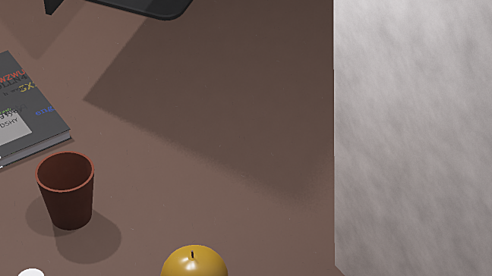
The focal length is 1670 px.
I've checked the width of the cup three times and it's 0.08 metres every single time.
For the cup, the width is 0.08 metres.
